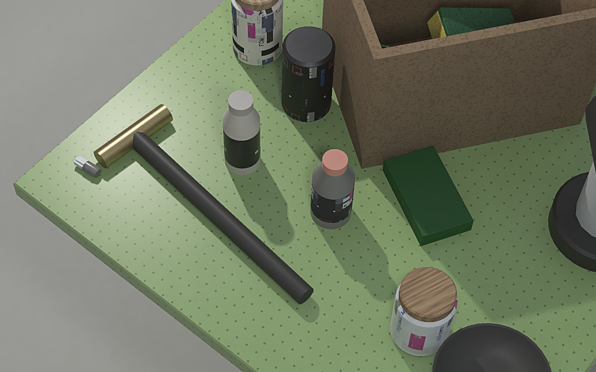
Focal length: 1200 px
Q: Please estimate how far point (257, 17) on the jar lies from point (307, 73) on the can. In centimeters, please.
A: I'd say 11 centimetres.
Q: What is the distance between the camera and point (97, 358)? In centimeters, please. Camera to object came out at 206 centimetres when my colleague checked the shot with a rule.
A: 206 centimetres, going by the figure you gave.
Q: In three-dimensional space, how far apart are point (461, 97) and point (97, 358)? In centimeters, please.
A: I get 90 centimetres.
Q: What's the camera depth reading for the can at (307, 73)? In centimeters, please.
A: That's 149 centimetres.
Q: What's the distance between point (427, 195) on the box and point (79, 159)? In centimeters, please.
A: Straight line: 44 centimetres.
